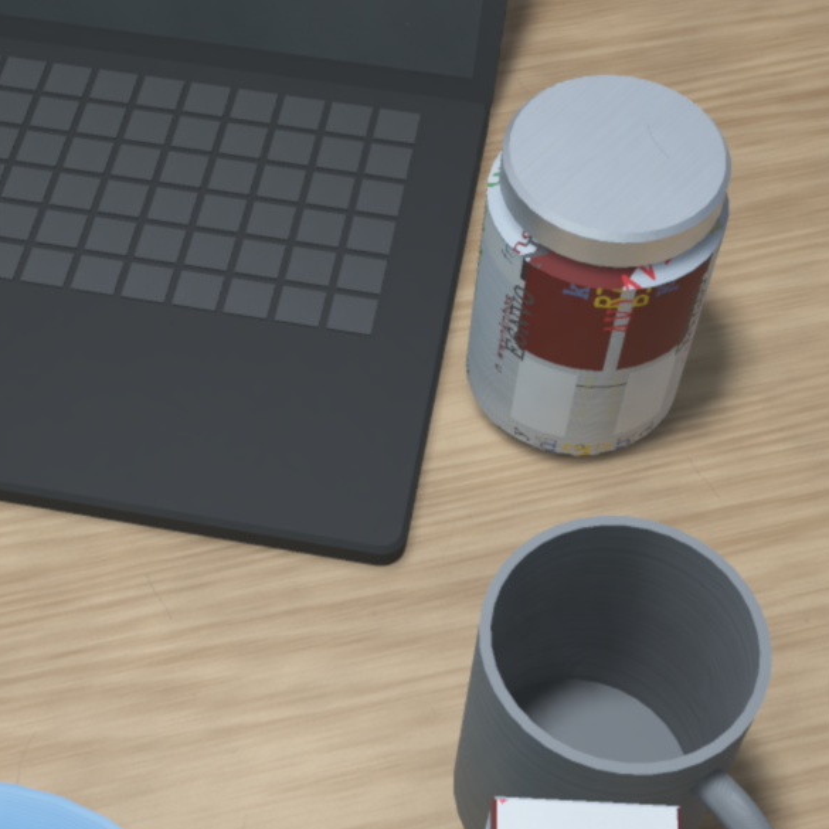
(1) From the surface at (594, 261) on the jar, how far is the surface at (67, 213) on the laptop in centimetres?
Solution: 22.2 centimetres
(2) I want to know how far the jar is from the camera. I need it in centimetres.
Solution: 50.4 centimetres
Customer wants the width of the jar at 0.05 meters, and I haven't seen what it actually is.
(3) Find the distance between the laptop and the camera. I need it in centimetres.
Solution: 63.7 centimetres
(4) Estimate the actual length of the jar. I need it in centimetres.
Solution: 12.7 centimetres
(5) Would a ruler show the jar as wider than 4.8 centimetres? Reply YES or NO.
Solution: YES
